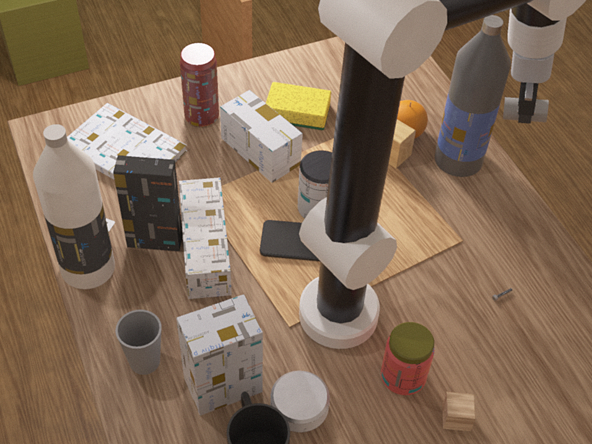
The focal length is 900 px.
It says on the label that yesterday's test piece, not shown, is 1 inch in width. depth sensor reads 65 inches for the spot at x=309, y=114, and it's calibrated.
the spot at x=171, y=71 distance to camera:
123.3 inches.
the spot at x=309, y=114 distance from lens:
65 inches.
